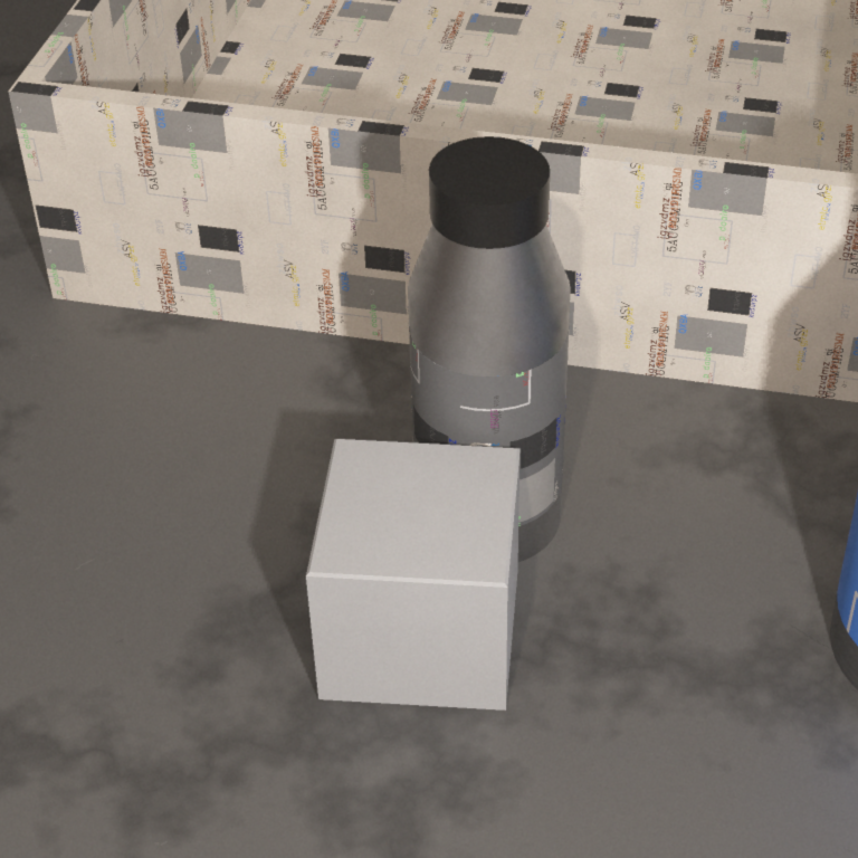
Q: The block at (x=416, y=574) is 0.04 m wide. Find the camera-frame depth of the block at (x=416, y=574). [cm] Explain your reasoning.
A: Real span = 4.0 cm, as given
Edges: (308, 567), (516, 579)
Span in the image = √((516 - 308)² + (579 - 567)²) = 208 px
Focal length ≈ 1720 px
Depth = focal length · real span / span in the image = 1720 · 4.0 / 208 = 33.1 cm
